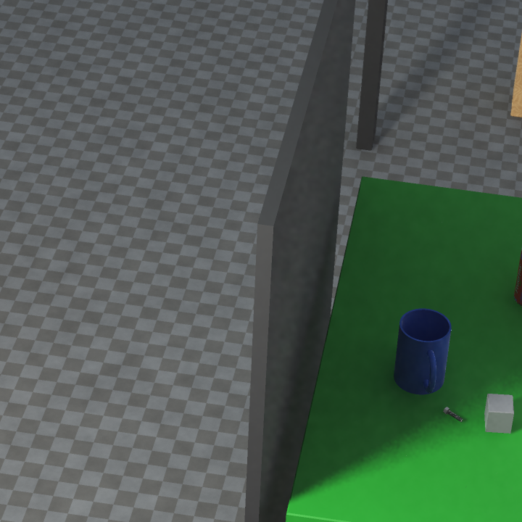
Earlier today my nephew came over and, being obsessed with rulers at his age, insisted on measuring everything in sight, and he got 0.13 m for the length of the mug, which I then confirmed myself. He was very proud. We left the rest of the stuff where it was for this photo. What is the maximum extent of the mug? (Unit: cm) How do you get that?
Physical span ~ 13.0 cm (your figure)
No estimate is needed, so the answer is 13.0 cm.
